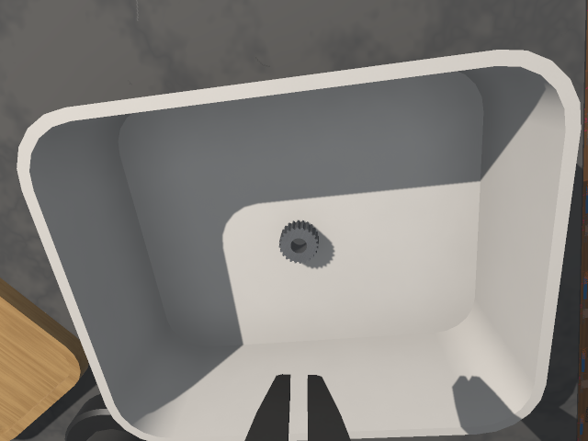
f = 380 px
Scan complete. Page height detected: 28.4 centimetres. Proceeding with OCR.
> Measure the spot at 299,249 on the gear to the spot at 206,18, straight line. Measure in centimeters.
Around 14.1 centimetres.
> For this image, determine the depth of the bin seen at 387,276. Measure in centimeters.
Around 25.2 centimetres.
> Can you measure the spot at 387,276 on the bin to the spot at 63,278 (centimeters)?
Around 18.5 centimetres.
